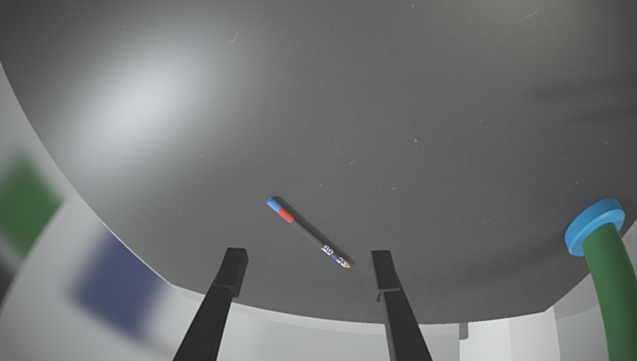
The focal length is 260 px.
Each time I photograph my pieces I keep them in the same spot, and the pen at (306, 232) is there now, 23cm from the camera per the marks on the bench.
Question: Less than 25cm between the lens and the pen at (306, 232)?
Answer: Yes.

